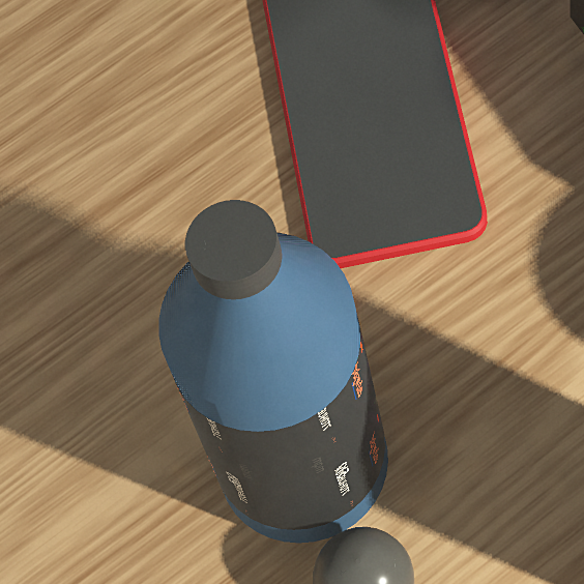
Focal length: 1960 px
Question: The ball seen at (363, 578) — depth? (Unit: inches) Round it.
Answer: approximately 29 inches

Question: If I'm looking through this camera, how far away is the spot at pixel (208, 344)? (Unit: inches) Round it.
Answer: approximately 26 inches

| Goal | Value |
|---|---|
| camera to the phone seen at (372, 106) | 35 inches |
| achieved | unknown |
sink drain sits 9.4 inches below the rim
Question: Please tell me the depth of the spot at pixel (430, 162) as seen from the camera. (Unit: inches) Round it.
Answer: approximately 33 inches

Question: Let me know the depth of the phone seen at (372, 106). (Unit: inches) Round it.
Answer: approximately 34 inches

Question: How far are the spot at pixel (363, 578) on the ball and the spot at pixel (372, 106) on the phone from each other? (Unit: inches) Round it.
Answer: approximately 9 inches

